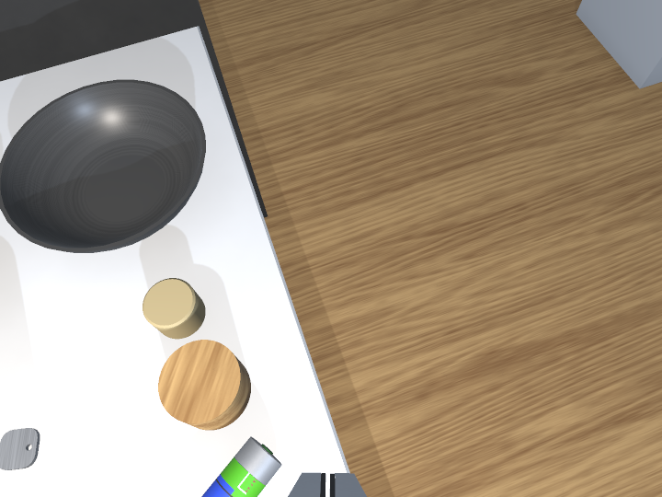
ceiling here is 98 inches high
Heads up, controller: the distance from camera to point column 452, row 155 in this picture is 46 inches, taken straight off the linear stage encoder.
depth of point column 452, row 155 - 46 inches.
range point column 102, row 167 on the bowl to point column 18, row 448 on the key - 8.4 inches.
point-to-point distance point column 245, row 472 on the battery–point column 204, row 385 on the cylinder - 2.2 inches.
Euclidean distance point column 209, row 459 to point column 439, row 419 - 27 inches.
